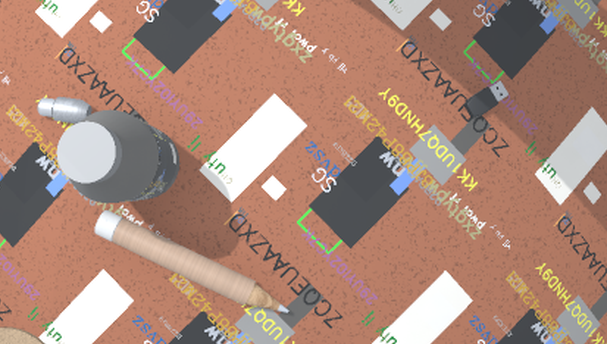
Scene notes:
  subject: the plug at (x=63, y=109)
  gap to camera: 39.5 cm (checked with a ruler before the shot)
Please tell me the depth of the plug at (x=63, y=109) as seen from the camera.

39.5 cm

